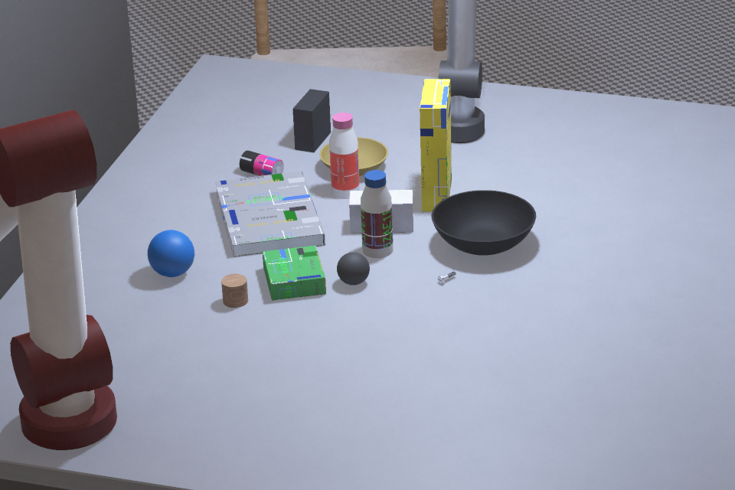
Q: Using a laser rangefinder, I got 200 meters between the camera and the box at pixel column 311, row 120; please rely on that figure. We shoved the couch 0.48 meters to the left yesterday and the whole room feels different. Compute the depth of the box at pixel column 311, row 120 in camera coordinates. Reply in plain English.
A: It looks closer to 3.21 meters, so I'd double-check that 200 meters.
